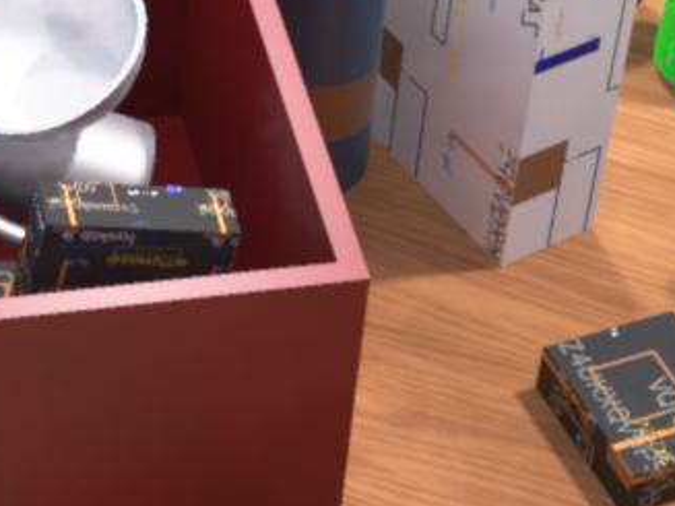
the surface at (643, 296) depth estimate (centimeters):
140.1
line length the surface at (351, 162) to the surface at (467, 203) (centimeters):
5.9
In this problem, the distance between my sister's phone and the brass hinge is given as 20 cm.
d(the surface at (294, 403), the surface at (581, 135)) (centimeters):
25.5
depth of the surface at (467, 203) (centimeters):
141.2
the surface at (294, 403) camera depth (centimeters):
119.2
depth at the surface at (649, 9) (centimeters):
156
